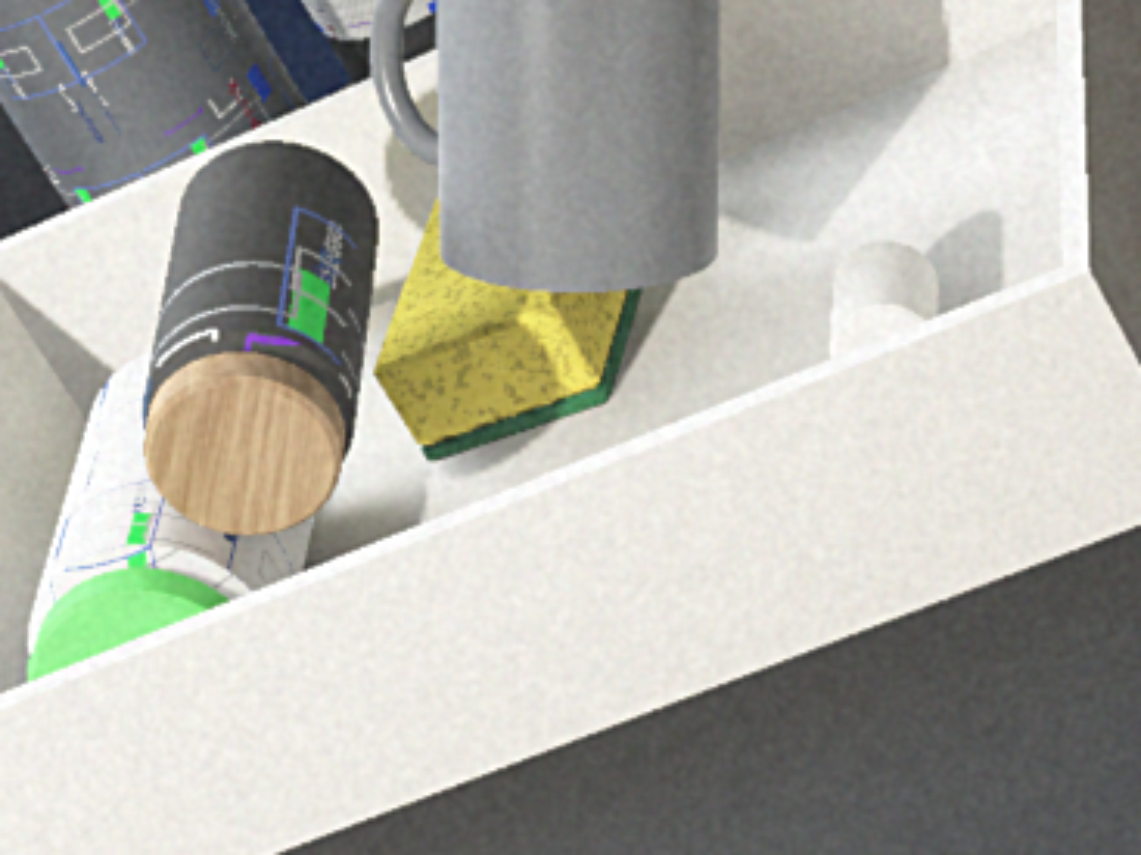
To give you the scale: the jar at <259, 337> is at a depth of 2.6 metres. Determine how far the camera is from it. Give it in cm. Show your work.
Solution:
Depth ~ 260.0 cm, as given
No estimate is needed, so the answer is 260.0 cm.
